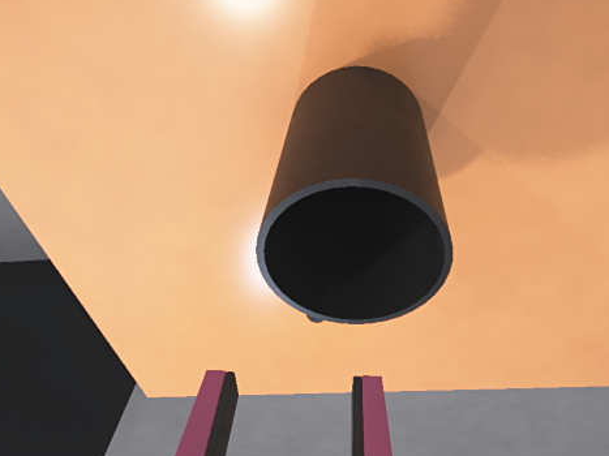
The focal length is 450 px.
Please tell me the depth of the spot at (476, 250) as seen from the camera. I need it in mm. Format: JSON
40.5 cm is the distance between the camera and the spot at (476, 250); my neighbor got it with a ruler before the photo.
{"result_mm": 405}
